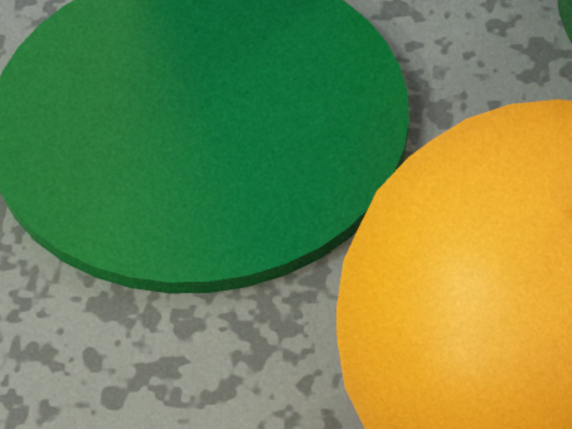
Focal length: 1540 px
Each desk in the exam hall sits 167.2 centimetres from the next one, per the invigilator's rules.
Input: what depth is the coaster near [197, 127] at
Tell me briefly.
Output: About 33.4 centimetres from the camera.
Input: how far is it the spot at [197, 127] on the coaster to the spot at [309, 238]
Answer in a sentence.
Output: The distance is about 3.9 centimetres.
